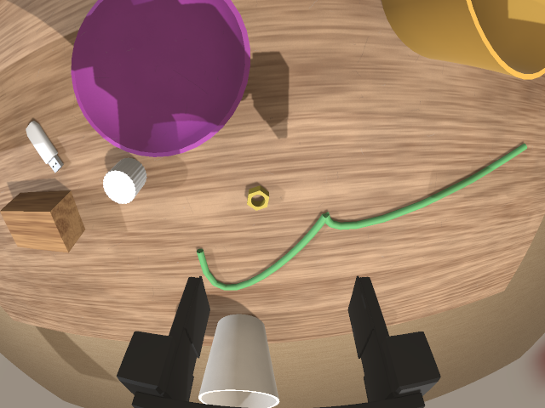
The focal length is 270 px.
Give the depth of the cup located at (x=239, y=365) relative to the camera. Estimated at 234 mm.
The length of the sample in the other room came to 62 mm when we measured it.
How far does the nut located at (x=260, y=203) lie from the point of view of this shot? Depth: 216 mm.
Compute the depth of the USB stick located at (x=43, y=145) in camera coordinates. Around 171 mm.
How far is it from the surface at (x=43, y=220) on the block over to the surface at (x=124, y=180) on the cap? approx 98 mm
